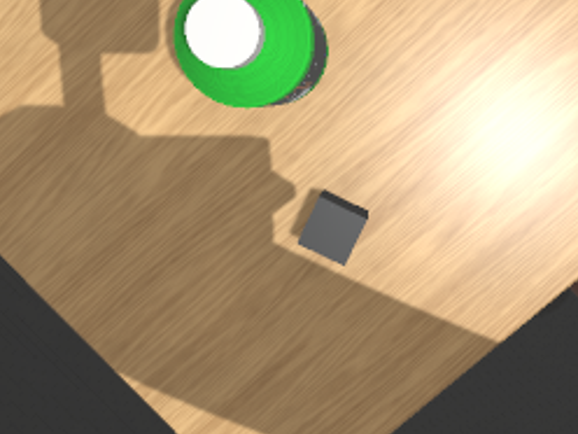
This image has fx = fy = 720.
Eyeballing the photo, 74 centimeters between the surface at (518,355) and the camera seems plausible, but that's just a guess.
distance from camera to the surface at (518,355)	137.6 centimeters
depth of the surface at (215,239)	45.3 centimeters
